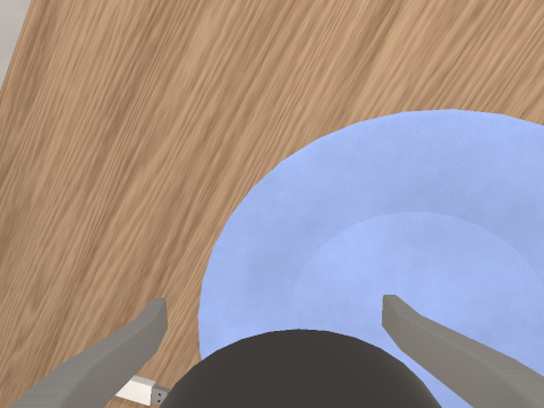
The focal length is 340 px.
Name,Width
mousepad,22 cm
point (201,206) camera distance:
22.8 cm
